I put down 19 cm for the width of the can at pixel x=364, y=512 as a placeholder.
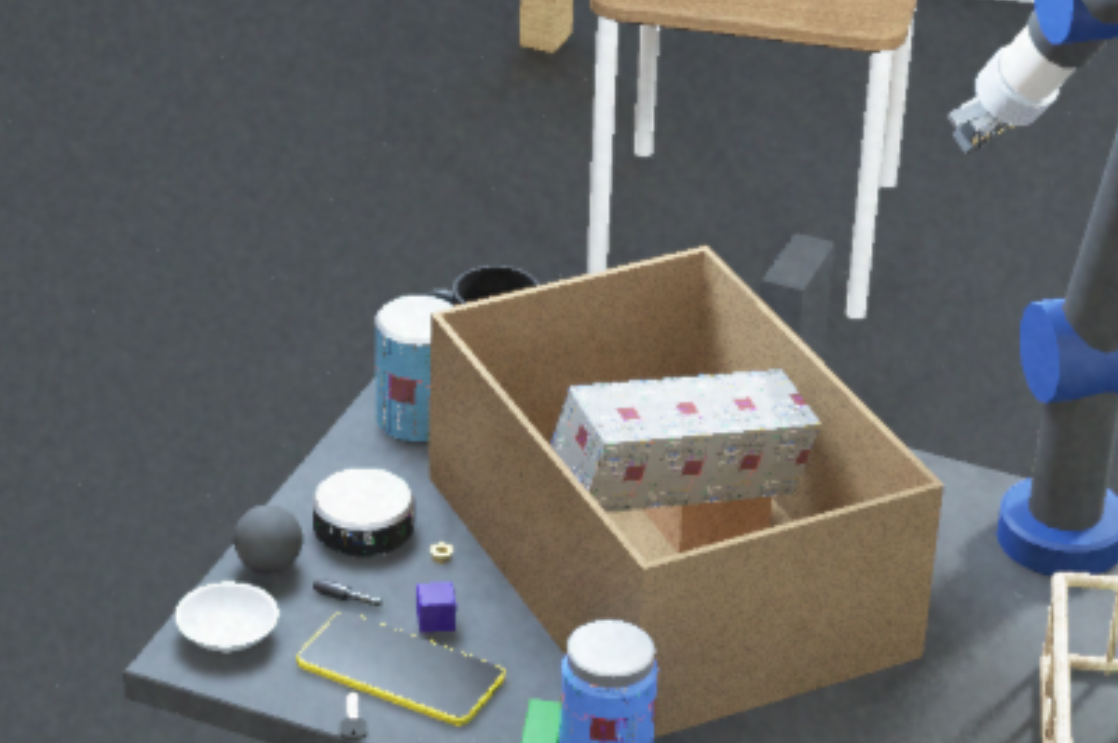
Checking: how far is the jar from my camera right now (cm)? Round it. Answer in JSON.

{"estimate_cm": 234}

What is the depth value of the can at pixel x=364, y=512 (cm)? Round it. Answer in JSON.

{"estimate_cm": 263}

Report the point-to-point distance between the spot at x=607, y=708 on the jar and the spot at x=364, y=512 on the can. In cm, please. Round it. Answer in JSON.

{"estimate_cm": 37}

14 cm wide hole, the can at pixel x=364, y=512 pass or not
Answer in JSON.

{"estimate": true}

